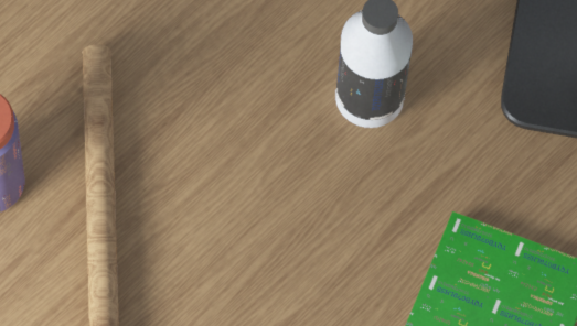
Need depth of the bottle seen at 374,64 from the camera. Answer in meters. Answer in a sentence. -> Measured from the camera, the bottle seen at 374,64 is 2.47 meters away.
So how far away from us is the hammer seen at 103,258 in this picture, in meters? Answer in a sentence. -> The range from the camera to the hammer seen at 103,258 is 2.49 meters.
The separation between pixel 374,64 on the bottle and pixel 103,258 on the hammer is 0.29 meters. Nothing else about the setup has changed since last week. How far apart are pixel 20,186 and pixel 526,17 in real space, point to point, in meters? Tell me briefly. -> The 3D distance between pixel 20,186 and pixel 526,17 comes to 0.49 meters.
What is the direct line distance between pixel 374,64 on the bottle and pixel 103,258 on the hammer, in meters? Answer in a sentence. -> The vector from pixel 374,64 on the bottle to pixel 103,258 on the hammer has a length of 0.29 meters.
